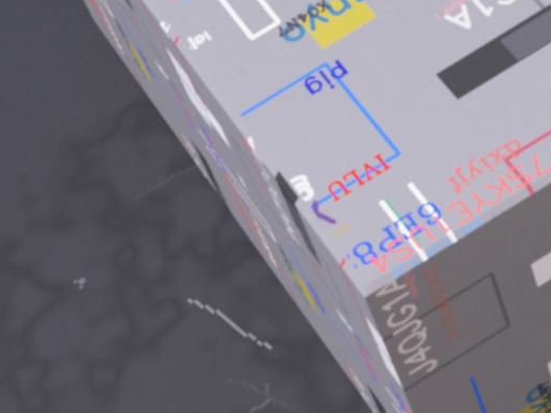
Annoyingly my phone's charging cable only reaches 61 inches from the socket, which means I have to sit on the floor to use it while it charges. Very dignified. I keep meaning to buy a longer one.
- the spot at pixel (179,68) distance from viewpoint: 11.6 inches
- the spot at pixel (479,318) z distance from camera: 10.4 inches
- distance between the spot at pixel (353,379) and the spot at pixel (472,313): 2.2 inches
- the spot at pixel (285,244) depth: 11.7 inches
